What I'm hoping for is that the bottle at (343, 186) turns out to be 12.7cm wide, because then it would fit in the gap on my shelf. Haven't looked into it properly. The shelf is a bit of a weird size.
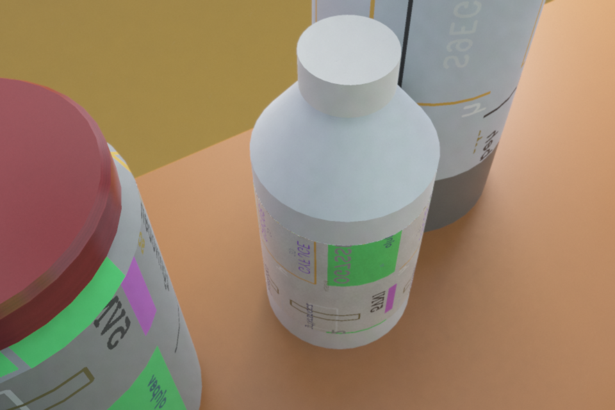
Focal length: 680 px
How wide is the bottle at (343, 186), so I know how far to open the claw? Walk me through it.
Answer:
Depth: about 22.4 cm
Endpoints: (251, 162), (430, 200)
Apparent span = sqrt((430 - 251)^2 + (200 - 162)^2) = 183 px
Real span = depth * apparent span / focal length = 22.4 * 183 / 680 = 6.0 cm
